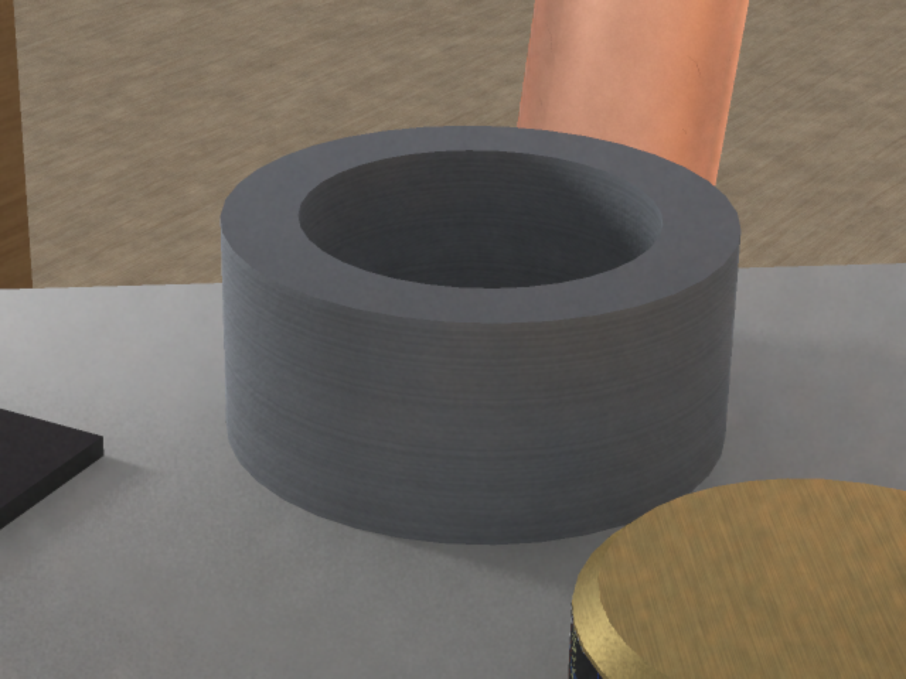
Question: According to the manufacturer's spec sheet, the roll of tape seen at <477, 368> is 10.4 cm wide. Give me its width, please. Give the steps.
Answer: True size ≈ 10.4 cm, as given
So the width is 10.4 cm.
